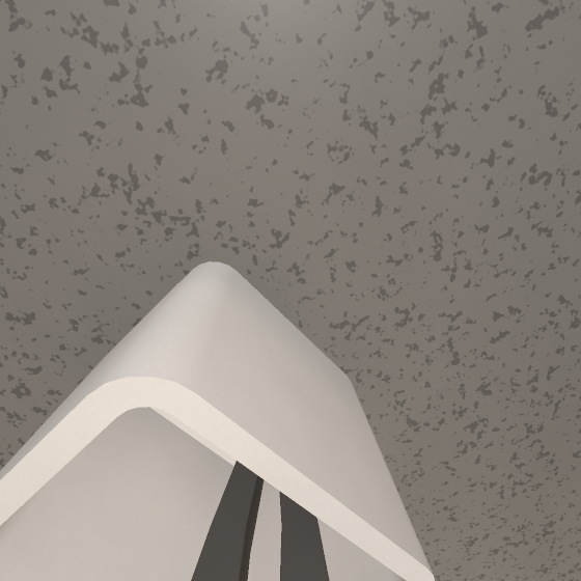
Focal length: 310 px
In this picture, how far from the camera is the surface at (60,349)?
13.6 cm

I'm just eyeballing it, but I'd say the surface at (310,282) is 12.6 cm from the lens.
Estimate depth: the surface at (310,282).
13.4 cm

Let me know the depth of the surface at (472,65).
11.2 cm

